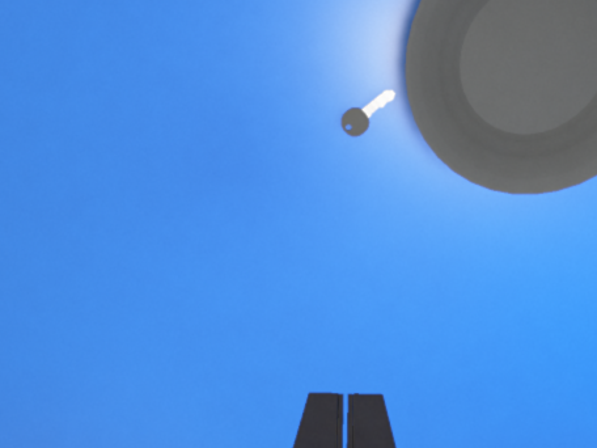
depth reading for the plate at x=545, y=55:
344 mm.
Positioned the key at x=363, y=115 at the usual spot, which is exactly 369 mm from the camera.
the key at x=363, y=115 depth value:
369 mm.
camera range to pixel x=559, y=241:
393 mm.
